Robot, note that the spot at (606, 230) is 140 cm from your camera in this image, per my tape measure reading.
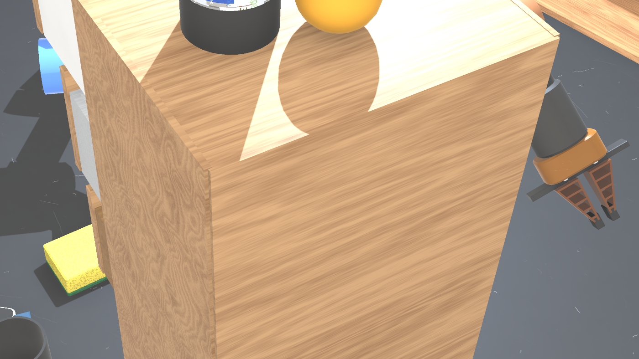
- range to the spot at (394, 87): 73 cm.
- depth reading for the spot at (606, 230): 140 cm.
